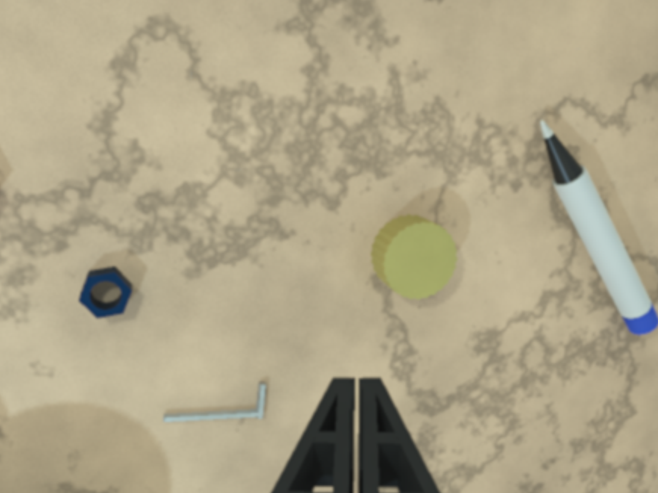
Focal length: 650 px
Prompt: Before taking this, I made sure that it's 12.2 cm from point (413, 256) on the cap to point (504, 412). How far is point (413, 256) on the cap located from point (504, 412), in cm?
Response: I get 12.2 cm.

